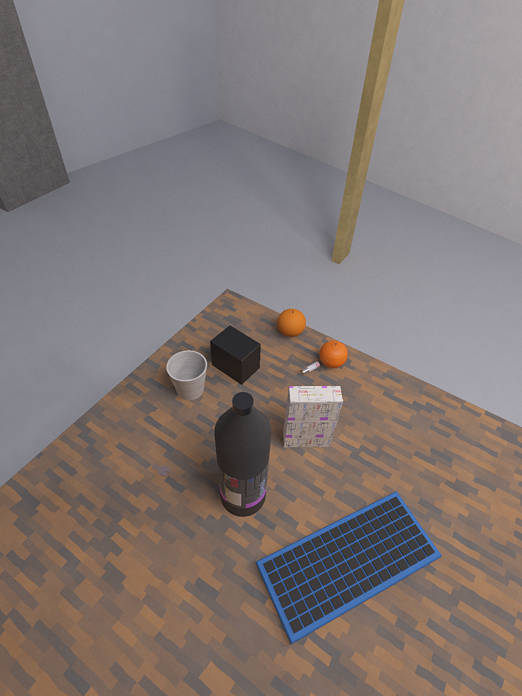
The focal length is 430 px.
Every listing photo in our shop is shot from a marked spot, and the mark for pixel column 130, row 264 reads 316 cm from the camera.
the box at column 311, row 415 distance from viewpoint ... 111 cm
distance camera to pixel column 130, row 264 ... 316 cm
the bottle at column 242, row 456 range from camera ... 86 cm
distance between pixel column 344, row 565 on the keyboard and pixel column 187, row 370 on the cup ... 70 cm
